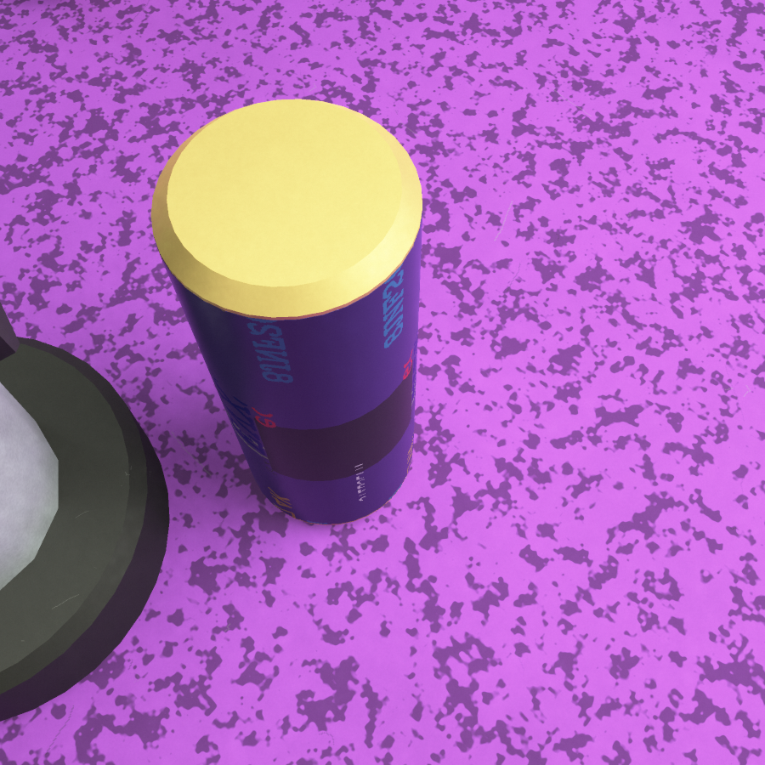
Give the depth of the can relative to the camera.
15.9 centimeters
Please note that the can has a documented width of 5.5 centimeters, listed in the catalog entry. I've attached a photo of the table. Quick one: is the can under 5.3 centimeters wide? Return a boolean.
False
